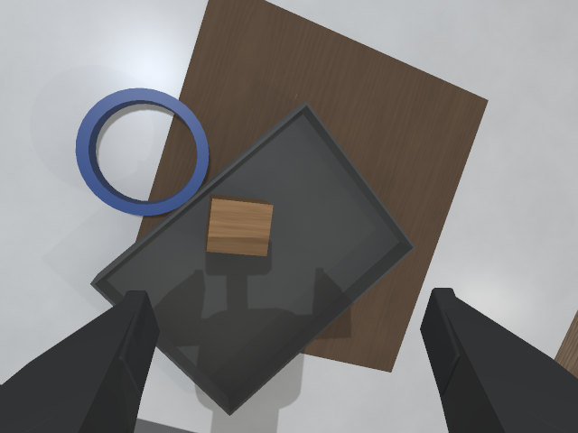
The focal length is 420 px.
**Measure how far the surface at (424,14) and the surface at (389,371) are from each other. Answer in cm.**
The Euclidean distance from the surface at (424,14) to the surface at (389,371) measures 33.3 cm.

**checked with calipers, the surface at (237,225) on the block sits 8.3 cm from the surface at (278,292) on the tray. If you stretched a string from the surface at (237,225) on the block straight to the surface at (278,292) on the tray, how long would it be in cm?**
The segment joining the surface at (237,225) on the block and the surface at (278,292) on the tray has a length of 8.3 cm.

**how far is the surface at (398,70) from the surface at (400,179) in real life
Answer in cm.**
The Euclidean distance from the surface at (400,179) to the surface at (398,70) measures 9.1 cm.

